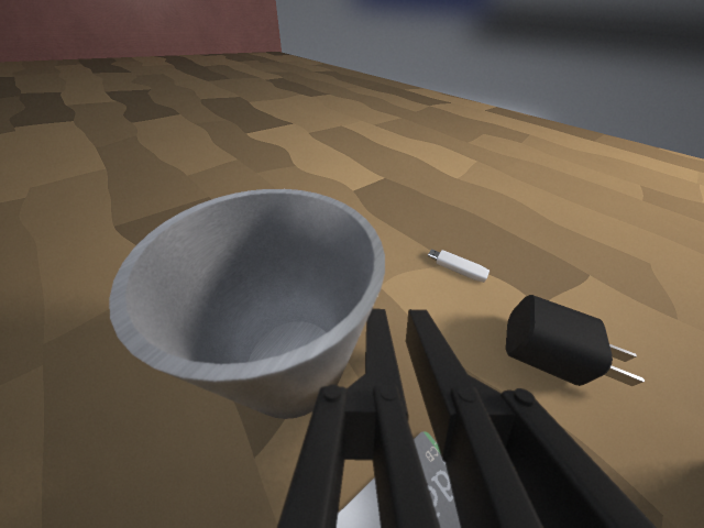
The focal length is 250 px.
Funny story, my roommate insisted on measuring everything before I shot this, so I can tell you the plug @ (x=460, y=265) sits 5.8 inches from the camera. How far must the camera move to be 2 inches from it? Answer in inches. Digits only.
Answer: 3.8
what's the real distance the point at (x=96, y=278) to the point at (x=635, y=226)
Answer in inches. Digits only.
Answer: 14.5
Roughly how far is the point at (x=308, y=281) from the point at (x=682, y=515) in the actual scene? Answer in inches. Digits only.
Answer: 5.8
